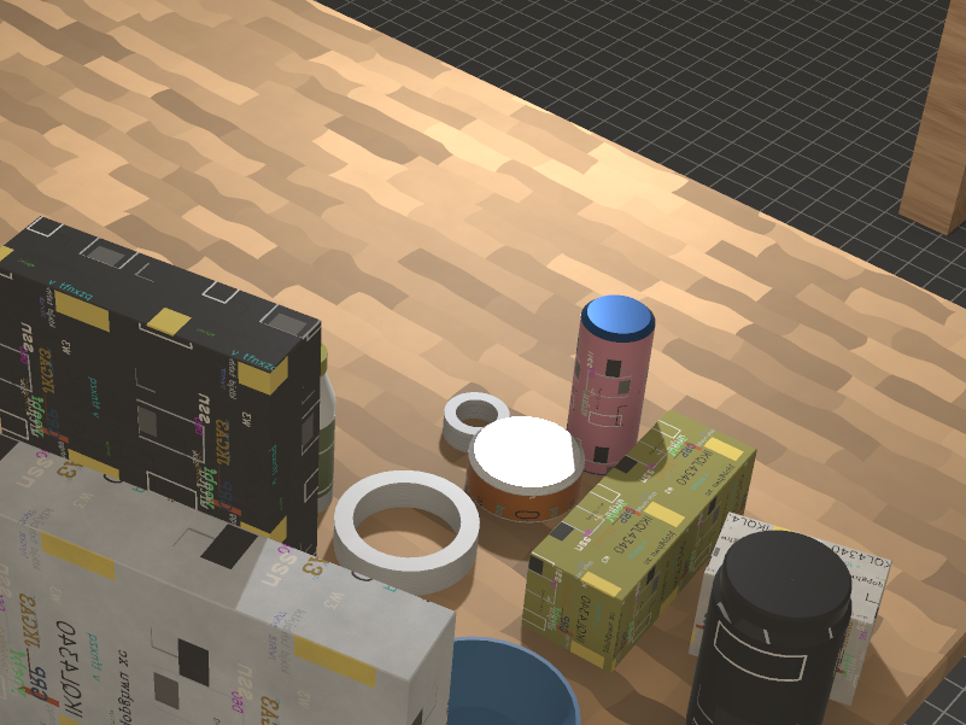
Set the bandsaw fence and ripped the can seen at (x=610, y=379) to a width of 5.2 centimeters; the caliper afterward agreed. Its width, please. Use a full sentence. The can seen at (x=610, y=379) has a width of 5.2 centimeters.
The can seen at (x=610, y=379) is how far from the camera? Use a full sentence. The can seen at (x=610, y=379) is at a depth of 138.1 centimeters.
